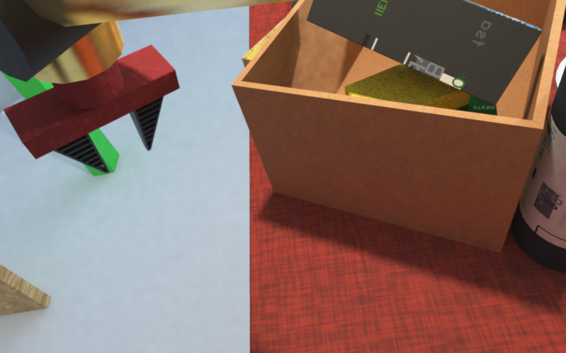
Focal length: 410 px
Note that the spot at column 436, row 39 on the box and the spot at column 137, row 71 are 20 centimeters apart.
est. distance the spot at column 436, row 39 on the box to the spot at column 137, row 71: 20 centimeters
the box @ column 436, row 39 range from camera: 26.1 centimeters
